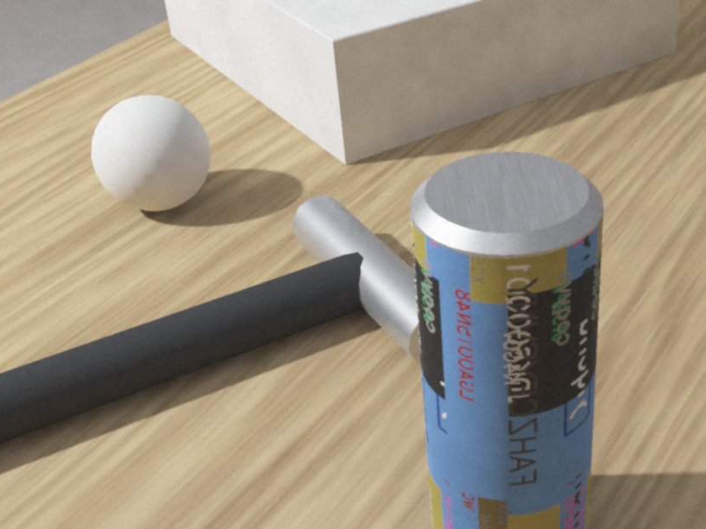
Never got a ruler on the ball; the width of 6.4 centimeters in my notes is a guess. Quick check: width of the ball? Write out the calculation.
Depth ≈ 53.9 cm
Endpoints: (103, 118), (198, 187)
Size in the image = √((198 - 103)² + (187 - 118)²) = 117 px
Focal length ≈ 1110 px
Real size = depth × size in the image / focal length = 53.9 × 117 / 1110 = 5.7 cm
